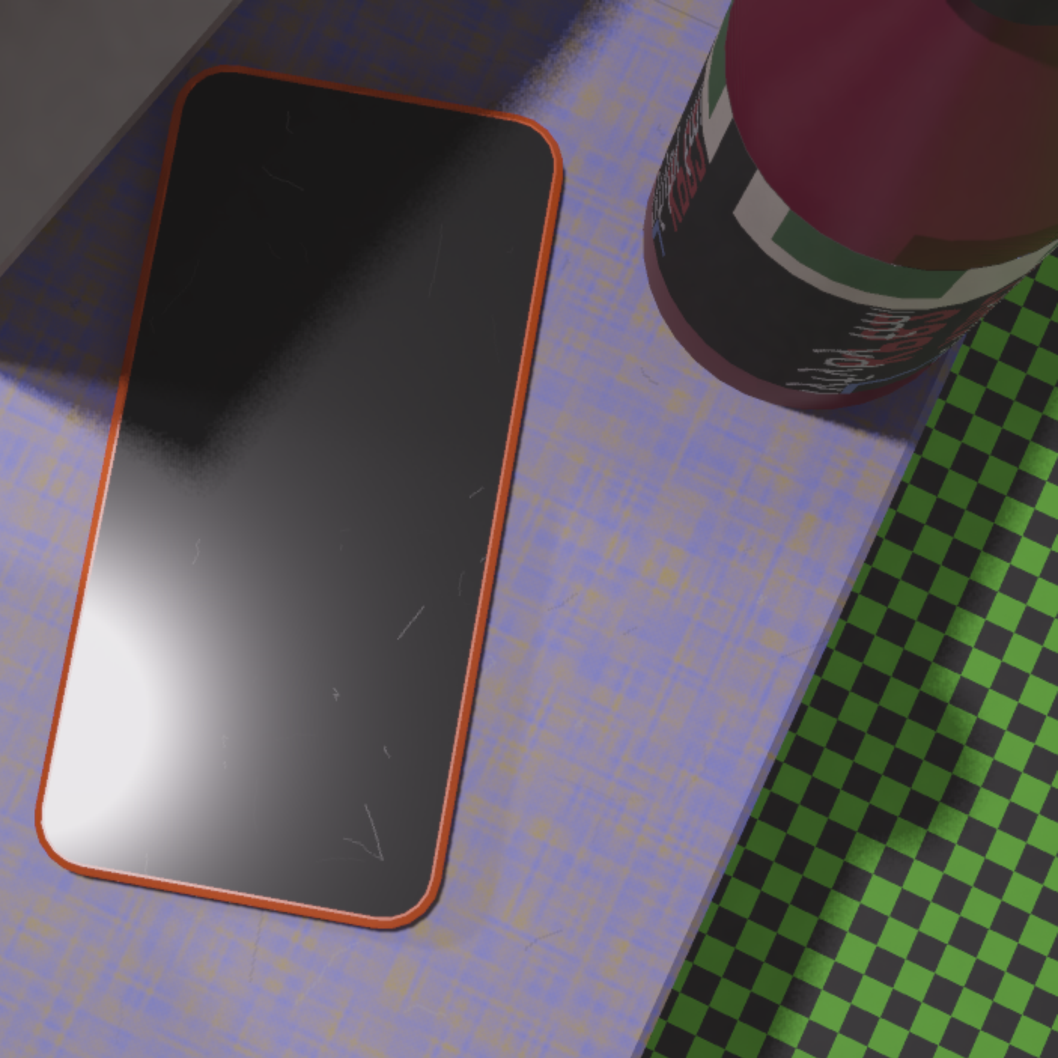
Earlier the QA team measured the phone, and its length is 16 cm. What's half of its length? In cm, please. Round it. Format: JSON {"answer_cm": 8}
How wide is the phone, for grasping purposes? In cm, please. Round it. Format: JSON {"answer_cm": 8}
